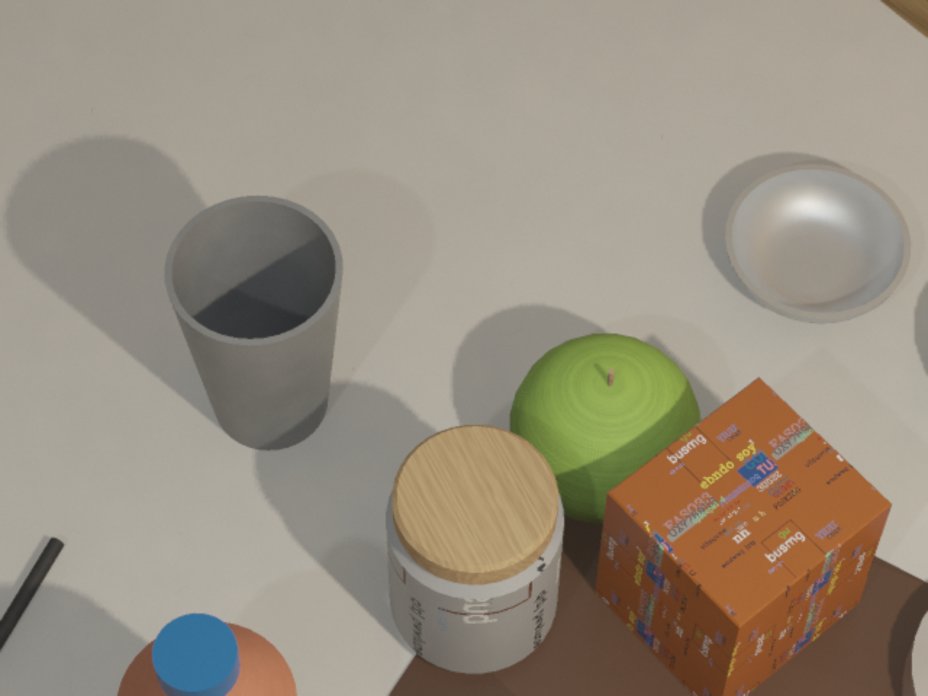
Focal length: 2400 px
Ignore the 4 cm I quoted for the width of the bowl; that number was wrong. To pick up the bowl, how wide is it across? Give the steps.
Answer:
Depth ≈ 109.2 cm
Opposite edges: (727, 243), (909, 243)
Span in pixels = 909 - 727 = 182 px
Actual span = depth × span in pixels / focal length = 109.2 × 182 / 2400 = 8.3 cm
